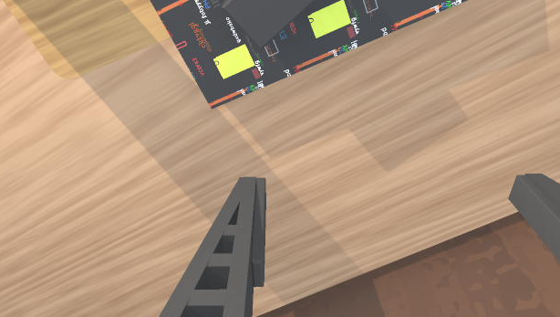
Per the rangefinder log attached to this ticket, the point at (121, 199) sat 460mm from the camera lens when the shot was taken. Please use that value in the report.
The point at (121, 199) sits 460mm from the camera.
